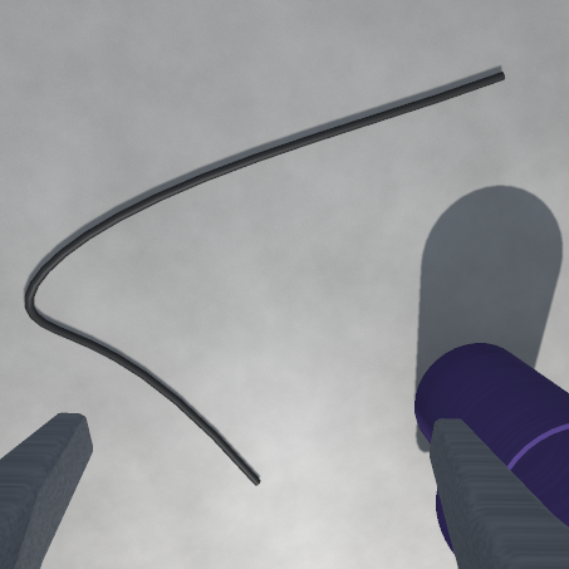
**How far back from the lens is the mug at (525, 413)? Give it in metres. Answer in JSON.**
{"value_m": 0.271}

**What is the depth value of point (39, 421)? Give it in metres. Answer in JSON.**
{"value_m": 0.342}

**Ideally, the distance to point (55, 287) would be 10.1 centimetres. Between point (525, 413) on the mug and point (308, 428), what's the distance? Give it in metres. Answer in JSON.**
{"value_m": 0.15}

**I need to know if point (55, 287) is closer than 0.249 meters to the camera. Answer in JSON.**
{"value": false}

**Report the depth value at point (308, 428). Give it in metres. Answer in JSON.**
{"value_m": 0.365}

